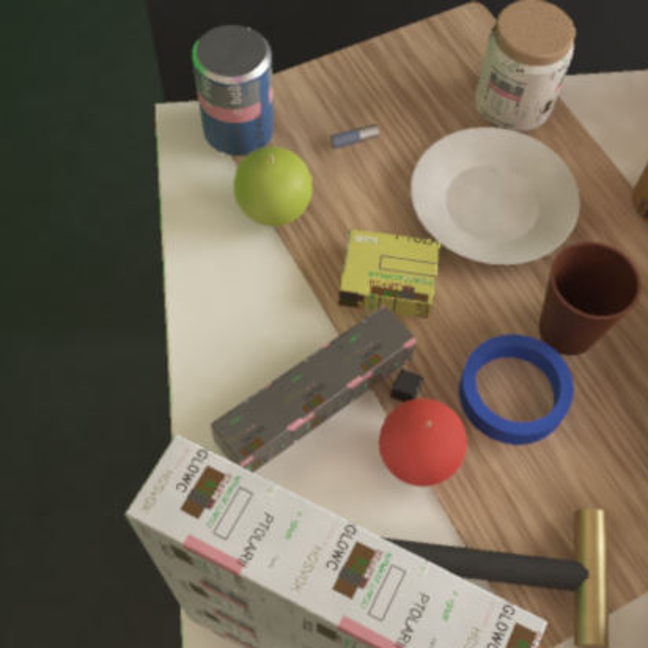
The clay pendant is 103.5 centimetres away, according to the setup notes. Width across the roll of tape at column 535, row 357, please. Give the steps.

Distance ≈ 77.9 cm
Opposite edges: (466, 365), (565, 414)
Size in the image = √((565 − 466)² + (414 − 365)²) = 110 px
Focal length ≈ 880 px
Real size = distance × size in the image ÷ focal length = 77.9 × 110 ÷ 880 = 9.7 cm
